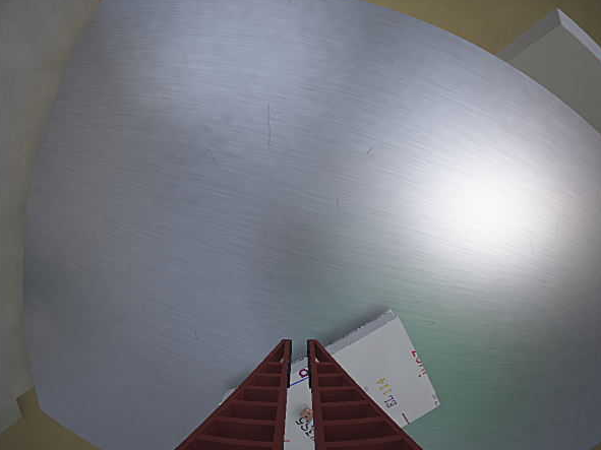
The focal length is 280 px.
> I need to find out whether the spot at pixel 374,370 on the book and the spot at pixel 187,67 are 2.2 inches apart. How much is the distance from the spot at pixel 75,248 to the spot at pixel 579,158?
26.8 inches
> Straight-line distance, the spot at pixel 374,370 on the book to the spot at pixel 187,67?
14.2 inches
